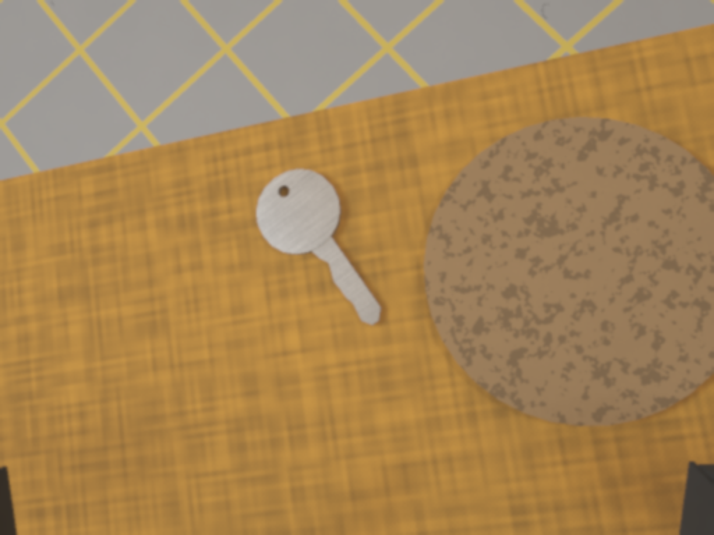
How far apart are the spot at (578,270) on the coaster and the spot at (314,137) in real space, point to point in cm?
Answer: 9.3
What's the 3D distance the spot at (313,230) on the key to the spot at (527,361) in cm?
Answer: 7.7
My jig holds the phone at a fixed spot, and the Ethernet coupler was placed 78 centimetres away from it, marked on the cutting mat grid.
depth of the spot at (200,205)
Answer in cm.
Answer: 21.4
